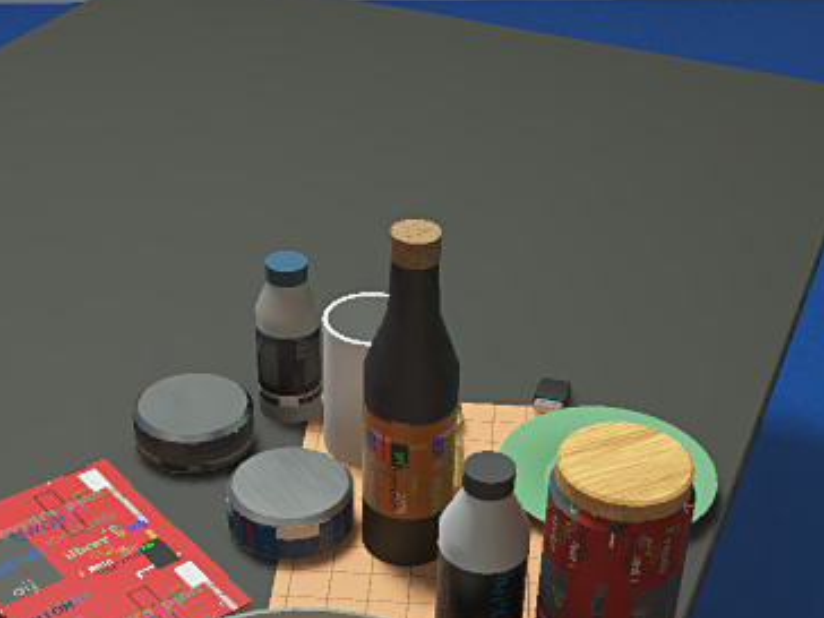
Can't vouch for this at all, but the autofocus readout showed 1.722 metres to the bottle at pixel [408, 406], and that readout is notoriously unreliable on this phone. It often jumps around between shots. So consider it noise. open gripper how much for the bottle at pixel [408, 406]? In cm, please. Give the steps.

Distance from the camera: about 87.7 cm
Edge pixels: (363, 392), (458, 392)
Size in the image = 458 - 363 = 95 px
Focal length: about 1430 px
Actual size = distance from the camera * size in the image / focal length = 87.7 * 95 / 1430 = 5.8 cm
